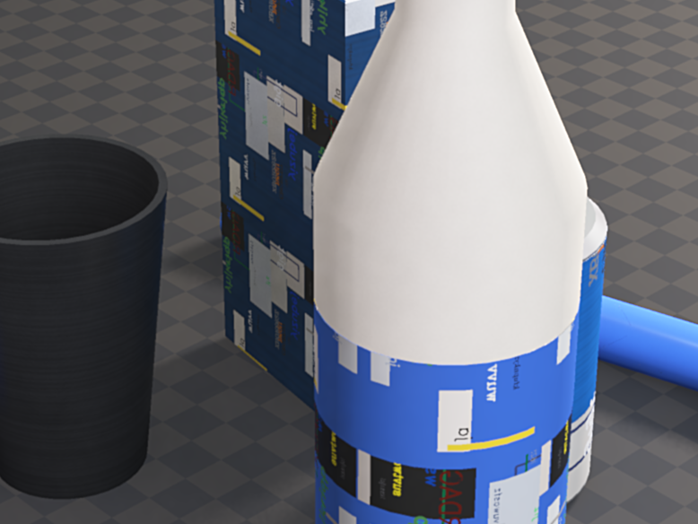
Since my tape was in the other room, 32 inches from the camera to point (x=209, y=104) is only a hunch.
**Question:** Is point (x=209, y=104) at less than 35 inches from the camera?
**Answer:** No

